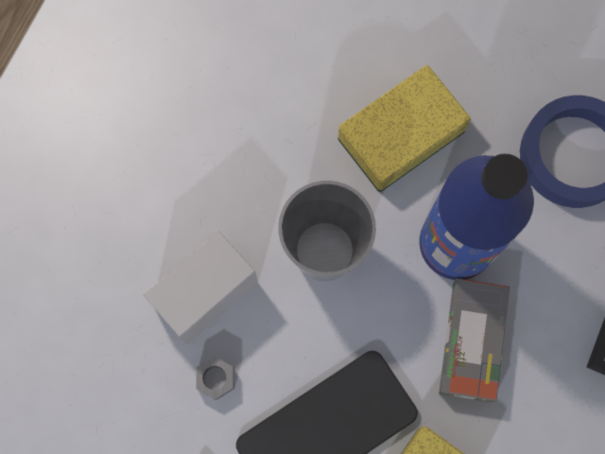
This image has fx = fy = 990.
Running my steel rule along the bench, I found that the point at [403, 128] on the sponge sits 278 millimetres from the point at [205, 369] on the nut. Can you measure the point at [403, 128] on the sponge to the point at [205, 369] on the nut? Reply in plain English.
A straight line from the point at [403, 128] on the sponge to the point at [205, 369] on the nut would be 278 millimetres long.
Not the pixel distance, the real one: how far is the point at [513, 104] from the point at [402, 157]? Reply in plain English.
As the crow flies, the point at [513, 104] to the point at [402, 157] is 132 millimetres.
